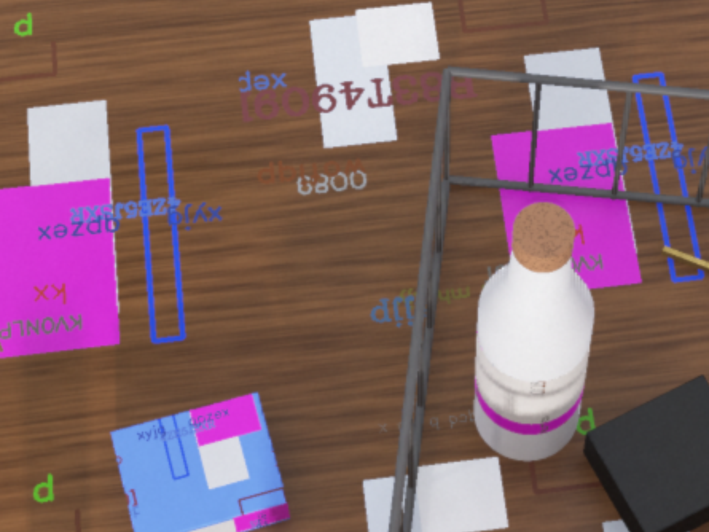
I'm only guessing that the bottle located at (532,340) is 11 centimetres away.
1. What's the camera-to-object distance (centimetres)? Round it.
approximately 113 centimetres
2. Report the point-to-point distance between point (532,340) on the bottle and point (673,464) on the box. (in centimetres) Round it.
approximately 15 centimetres
